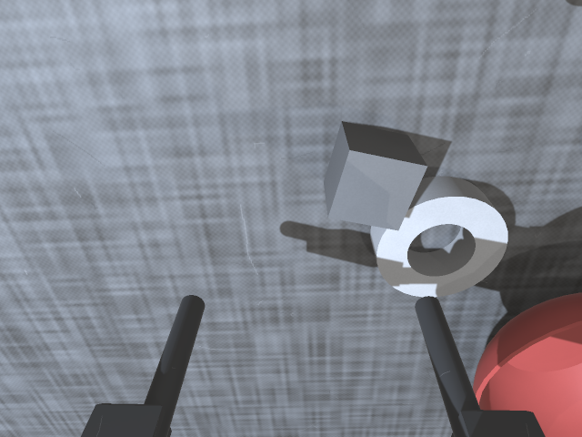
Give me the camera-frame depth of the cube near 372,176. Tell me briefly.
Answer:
Estimated at 15.2 centimetres.
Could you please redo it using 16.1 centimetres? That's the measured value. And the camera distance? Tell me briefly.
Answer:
It's 16.1 centimetres away.
